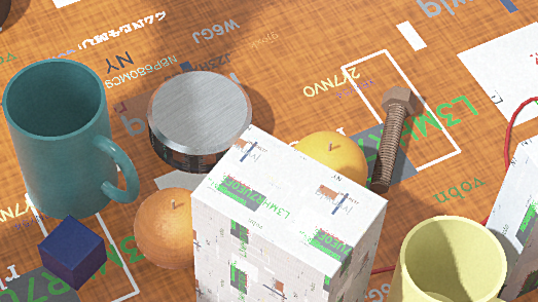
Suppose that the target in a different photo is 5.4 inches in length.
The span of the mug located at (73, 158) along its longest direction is 5 inches.
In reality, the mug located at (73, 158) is 2.8 inches wide.
